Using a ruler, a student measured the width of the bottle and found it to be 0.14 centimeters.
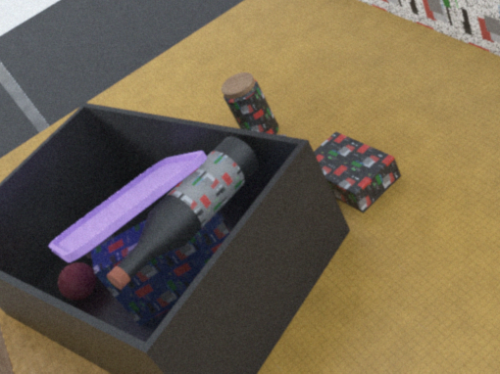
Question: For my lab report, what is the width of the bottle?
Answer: Roughly 7.3 centimeters. The 0.14 centimeters figure must have the wrong number or unit.

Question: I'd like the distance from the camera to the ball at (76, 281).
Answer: 127.4 centimeters.

